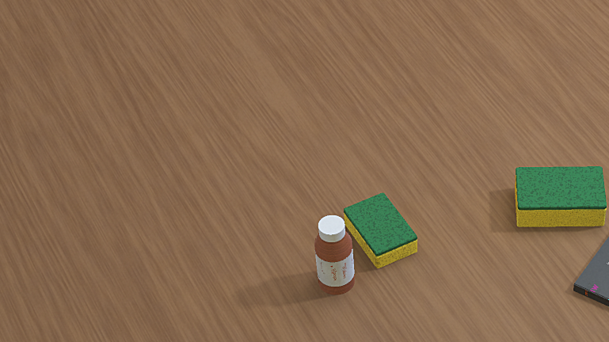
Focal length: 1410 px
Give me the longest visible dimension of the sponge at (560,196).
0.11 meters
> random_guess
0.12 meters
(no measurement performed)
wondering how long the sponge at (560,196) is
0.11 meters
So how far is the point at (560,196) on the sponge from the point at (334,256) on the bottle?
0.29 meters
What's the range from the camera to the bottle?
1.6 meters
